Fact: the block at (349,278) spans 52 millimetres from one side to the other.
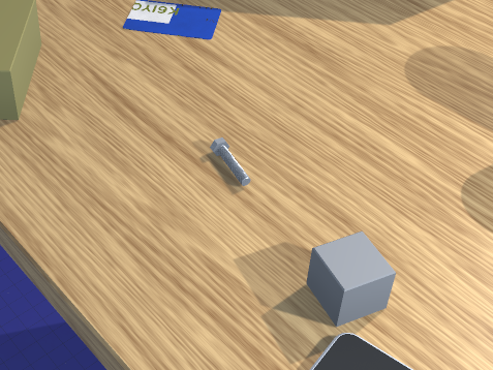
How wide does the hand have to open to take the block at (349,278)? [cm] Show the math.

True size ≈ 5.2 cm (your figure)
There's nothing to calculate: the width is 5.2 cm.
